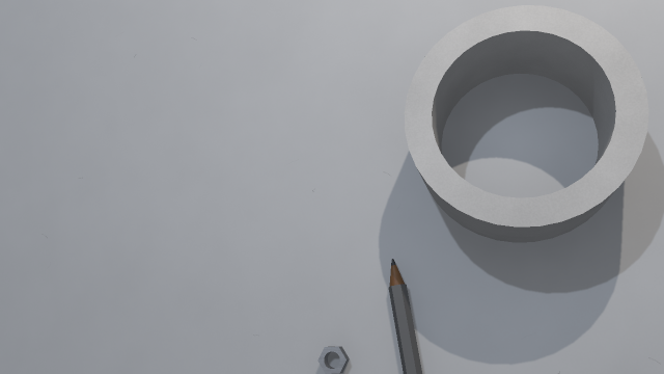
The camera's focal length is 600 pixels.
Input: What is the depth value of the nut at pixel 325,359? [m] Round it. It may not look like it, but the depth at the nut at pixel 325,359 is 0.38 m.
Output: 0.38 m
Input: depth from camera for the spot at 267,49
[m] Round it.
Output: about 0.45 m
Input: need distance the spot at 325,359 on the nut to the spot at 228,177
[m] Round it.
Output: about 0.15 m
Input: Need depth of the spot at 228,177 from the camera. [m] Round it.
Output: about 0.43 m
